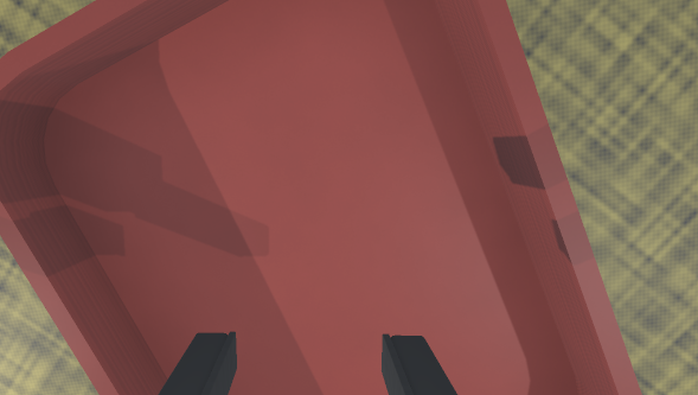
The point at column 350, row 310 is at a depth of 195 mm.
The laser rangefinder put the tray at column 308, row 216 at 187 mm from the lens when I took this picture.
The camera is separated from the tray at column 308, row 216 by 187 mm.
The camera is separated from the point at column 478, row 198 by 192 mm.
